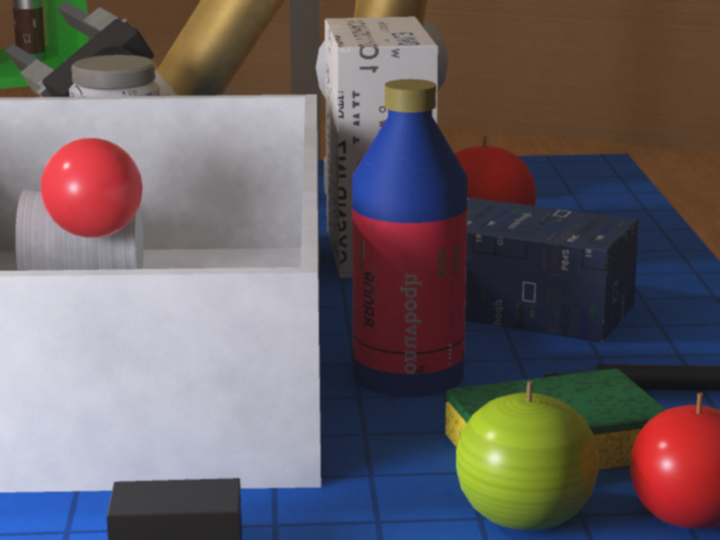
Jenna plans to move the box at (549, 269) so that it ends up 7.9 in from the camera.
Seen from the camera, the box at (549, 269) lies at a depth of 40.2 in.
